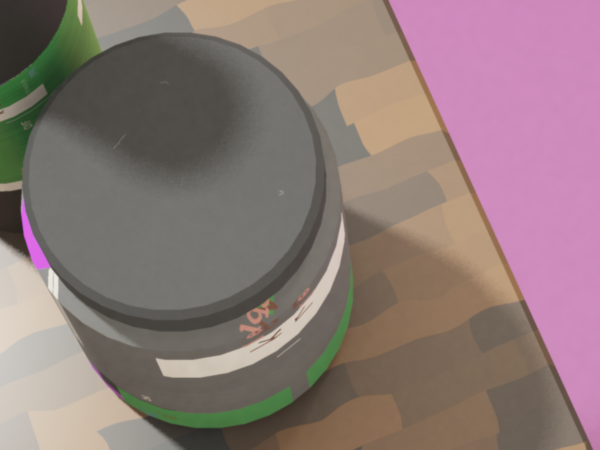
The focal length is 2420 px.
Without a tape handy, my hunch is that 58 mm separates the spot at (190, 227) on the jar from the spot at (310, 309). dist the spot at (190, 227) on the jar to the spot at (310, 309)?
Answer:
About 49 mm
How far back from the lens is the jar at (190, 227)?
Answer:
About 594 mm
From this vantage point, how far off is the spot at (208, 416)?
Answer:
About 675 mm
